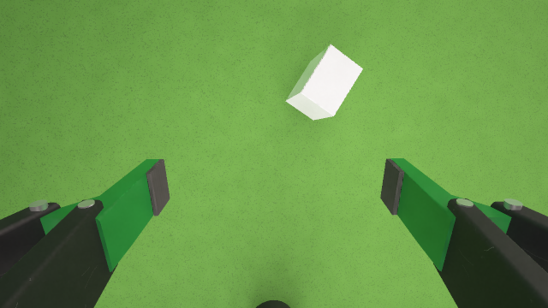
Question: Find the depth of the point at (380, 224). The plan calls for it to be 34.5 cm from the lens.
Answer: It's about 30 cm away.

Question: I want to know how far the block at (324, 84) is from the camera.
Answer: I'd say 22.5 cm.

